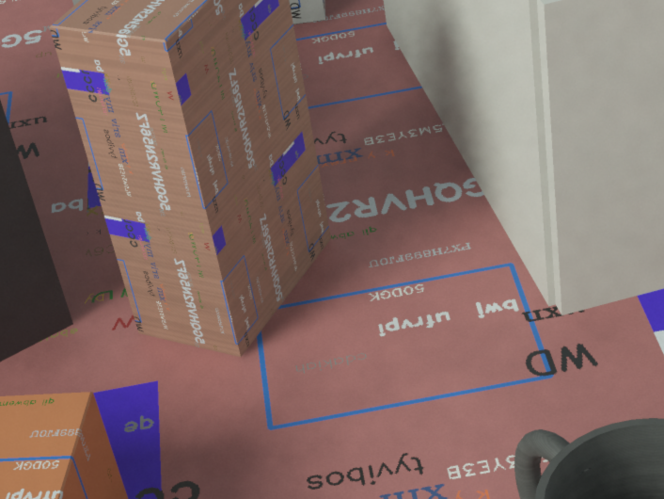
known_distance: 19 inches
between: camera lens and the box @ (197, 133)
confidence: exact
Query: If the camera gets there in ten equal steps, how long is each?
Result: That would be 1.9 inches.
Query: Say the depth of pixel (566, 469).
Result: The camera is 15 inches from pixel (566, 469).
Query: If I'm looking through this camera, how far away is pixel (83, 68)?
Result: That's 18.9 inches.
